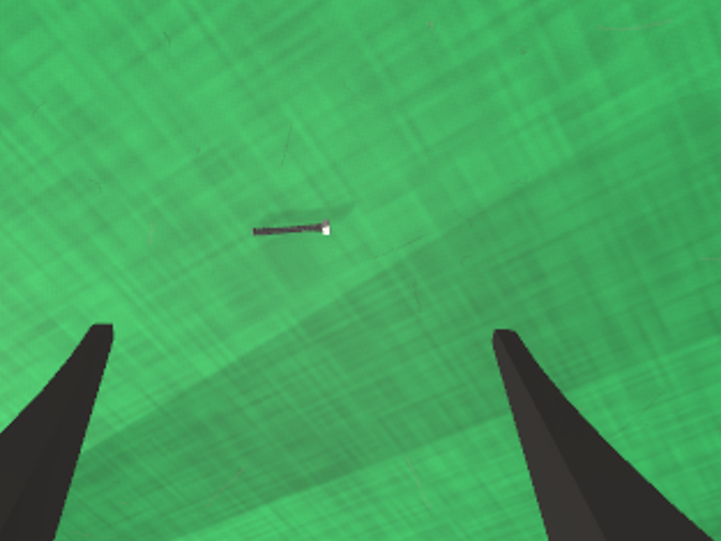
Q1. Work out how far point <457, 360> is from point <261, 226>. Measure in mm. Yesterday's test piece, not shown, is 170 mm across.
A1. about 89 mm

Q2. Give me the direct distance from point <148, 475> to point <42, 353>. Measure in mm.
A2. about 73 mm

